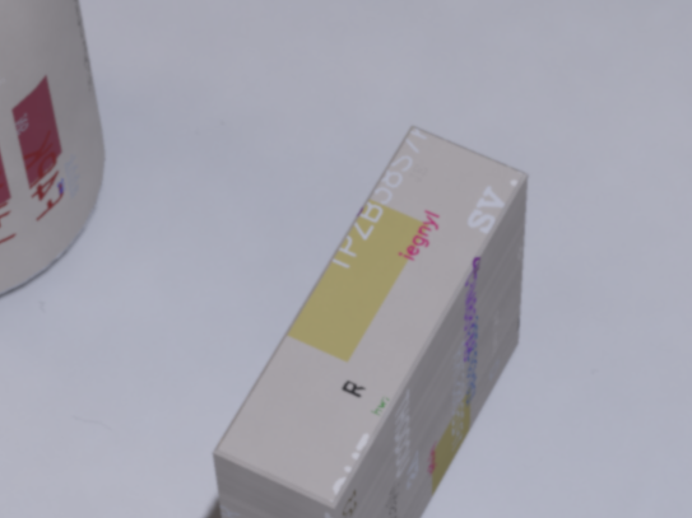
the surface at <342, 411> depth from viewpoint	0.528m
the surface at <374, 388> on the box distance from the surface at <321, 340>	0.014m
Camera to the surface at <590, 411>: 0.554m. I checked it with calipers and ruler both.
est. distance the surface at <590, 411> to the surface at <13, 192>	0.12m
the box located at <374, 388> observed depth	0.485m
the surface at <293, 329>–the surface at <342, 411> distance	0.018m
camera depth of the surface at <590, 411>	0.554m
